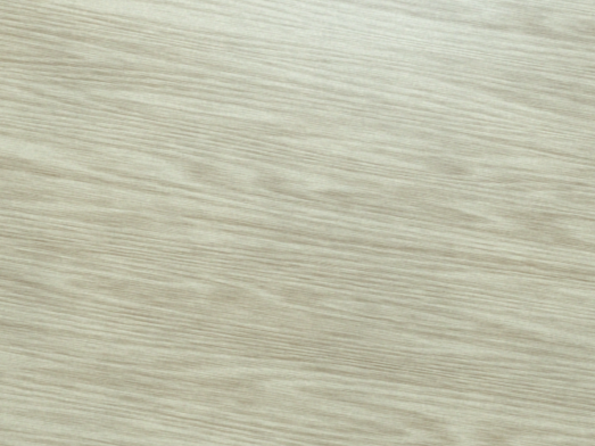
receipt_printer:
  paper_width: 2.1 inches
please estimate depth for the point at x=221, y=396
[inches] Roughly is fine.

32 inches or so.

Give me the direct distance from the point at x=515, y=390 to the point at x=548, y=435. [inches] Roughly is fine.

Somewhere around 1 inch.

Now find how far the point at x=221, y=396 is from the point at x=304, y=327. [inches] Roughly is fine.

Looks like 2 inches.

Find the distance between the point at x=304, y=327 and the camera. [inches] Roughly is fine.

Somewhere near 33 inches.

